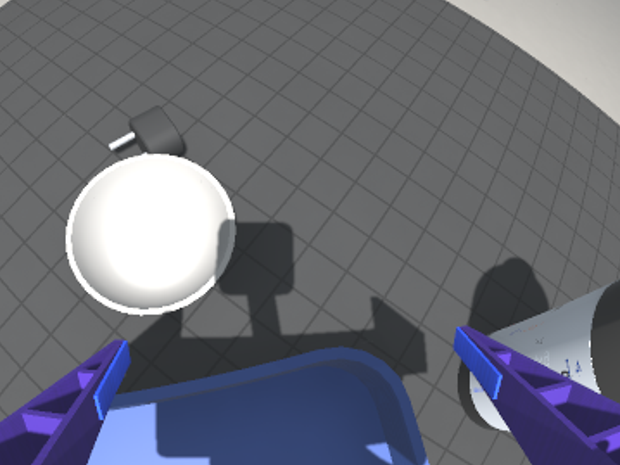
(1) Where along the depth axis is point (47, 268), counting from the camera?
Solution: About 22.4 cm
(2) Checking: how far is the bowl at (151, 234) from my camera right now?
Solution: About 24.1 cm
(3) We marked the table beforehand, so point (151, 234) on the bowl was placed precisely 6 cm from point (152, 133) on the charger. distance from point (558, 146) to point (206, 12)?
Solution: About 32.5 cm
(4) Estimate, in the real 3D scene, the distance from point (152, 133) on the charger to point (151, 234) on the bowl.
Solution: 6 cm
